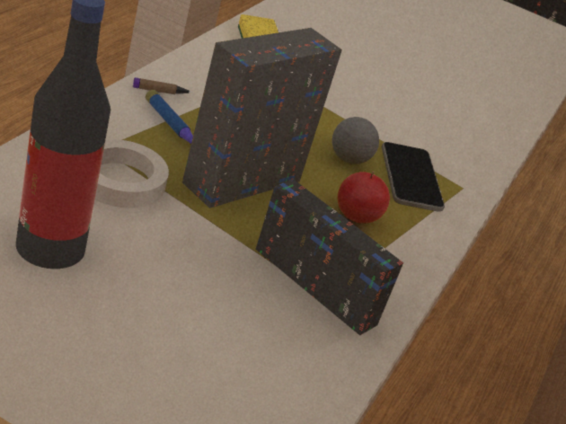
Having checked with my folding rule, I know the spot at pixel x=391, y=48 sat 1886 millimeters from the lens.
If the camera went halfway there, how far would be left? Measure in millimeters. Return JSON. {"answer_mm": 943}
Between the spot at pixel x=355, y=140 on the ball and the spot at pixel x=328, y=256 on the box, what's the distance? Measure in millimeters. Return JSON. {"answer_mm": 320}
